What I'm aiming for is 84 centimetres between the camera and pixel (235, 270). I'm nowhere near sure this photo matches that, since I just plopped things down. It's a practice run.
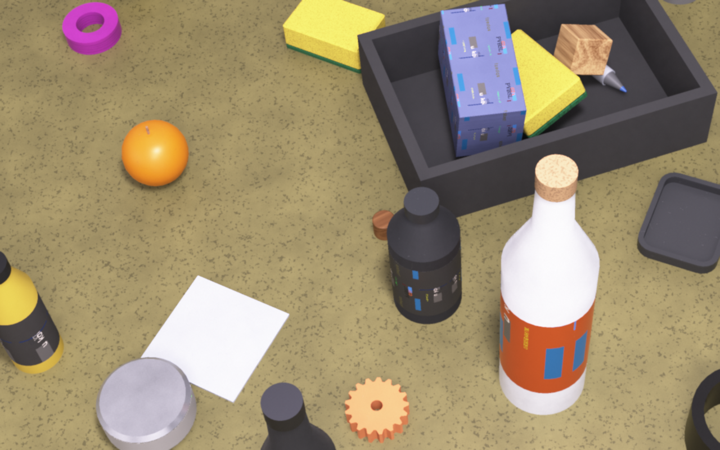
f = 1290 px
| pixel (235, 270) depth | 125.2 centimetres |
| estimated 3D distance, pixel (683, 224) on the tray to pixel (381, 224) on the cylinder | 28.9 centimetres |
